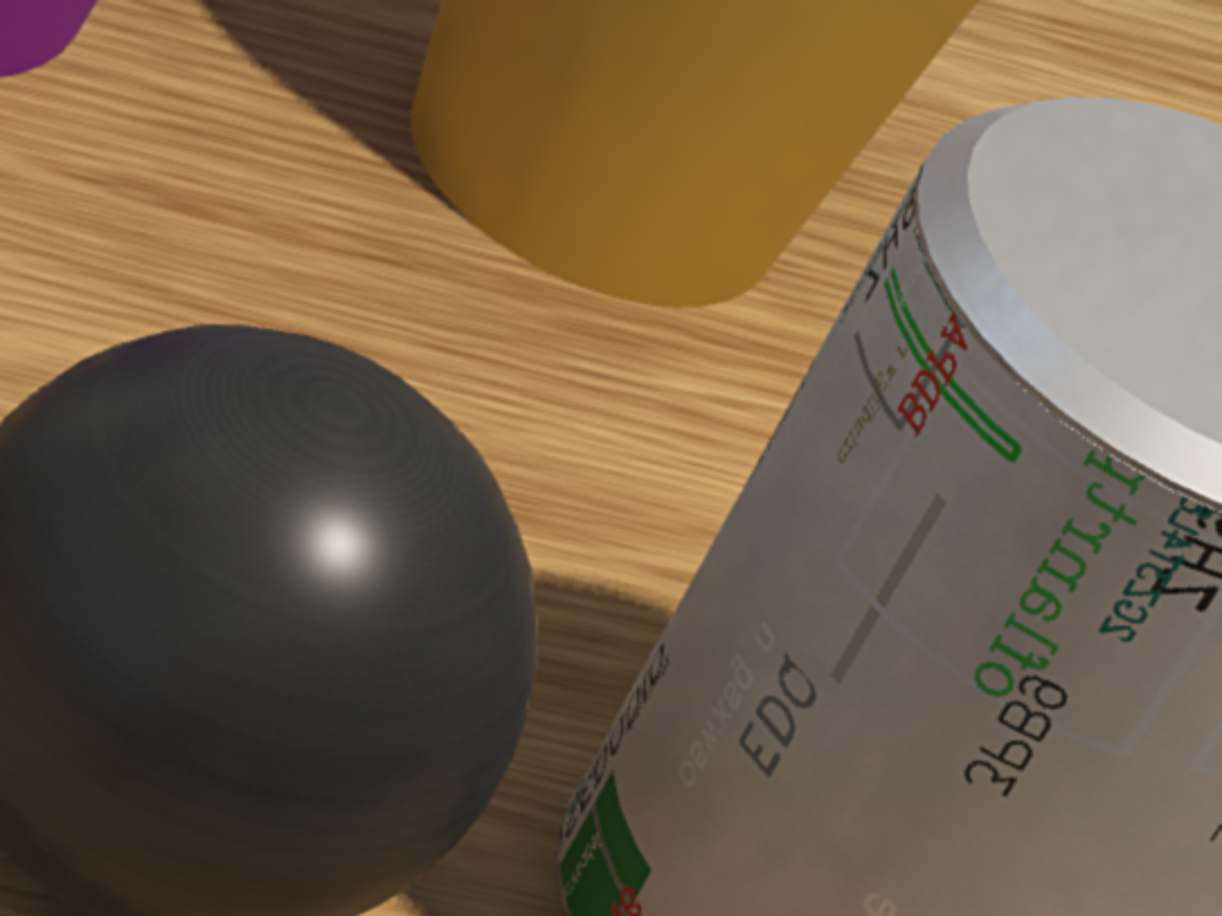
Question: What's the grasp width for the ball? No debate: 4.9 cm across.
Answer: The stated value is 4.9 cm.

